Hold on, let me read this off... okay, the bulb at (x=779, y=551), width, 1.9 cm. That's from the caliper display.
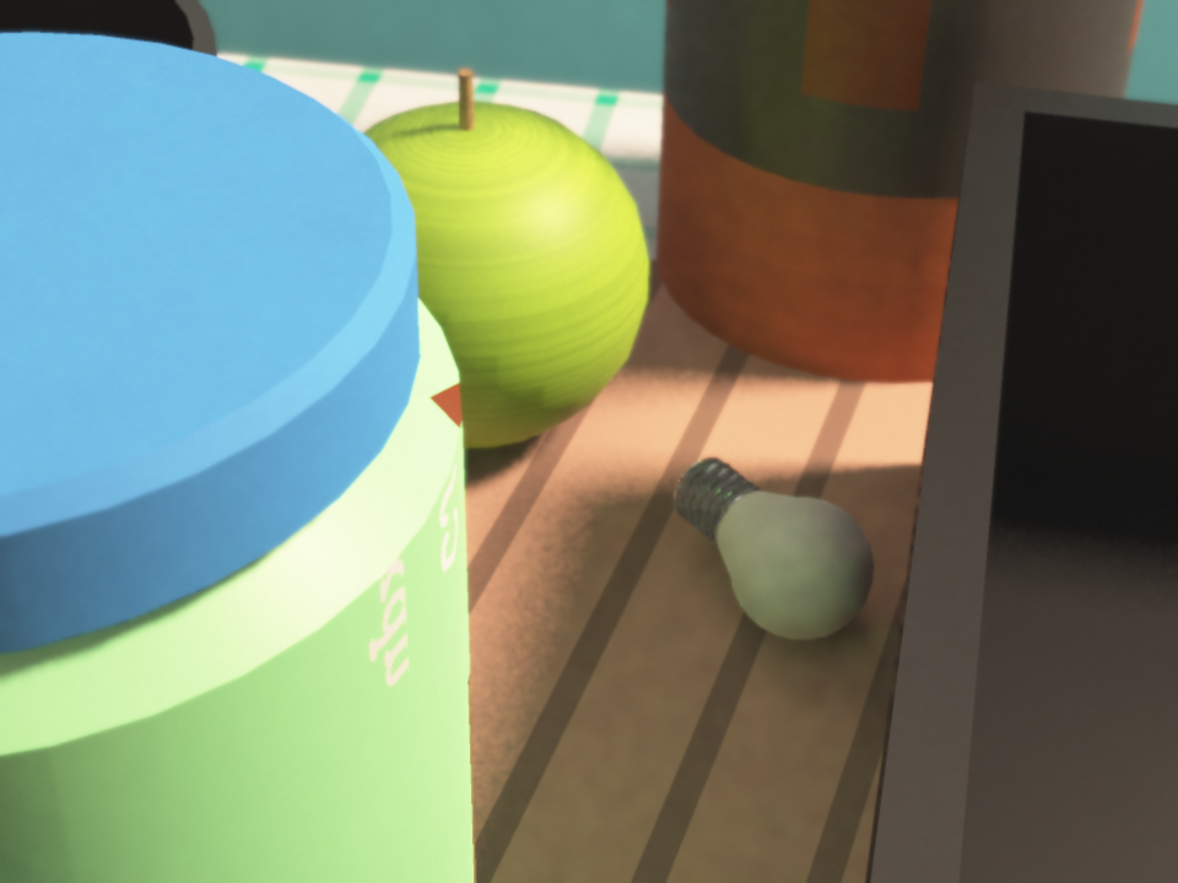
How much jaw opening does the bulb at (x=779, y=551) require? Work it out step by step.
Physical size = 1.9 cm, as given
There's nothing to calculate: the width is 1.9 cm.
